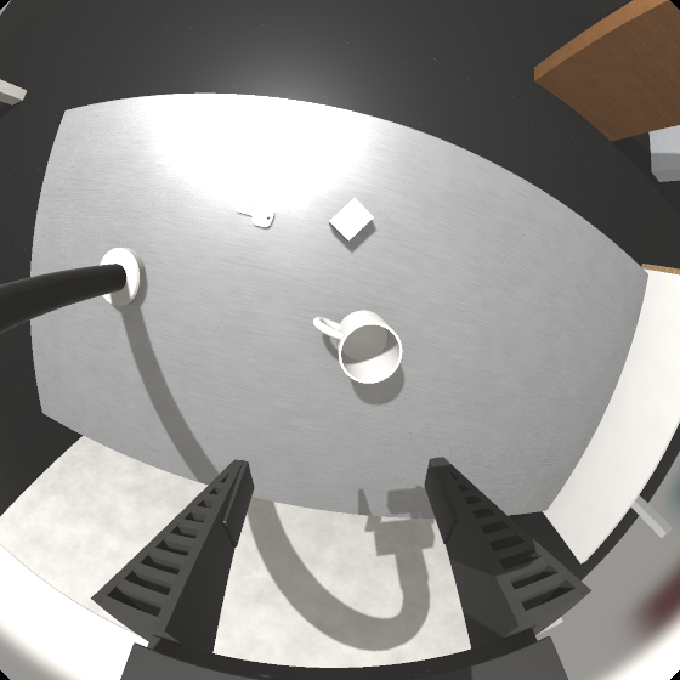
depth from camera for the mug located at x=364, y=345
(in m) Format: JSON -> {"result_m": 0.408}
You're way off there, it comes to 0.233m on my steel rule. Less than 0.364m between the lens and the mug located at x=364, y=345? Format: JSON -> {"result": true}
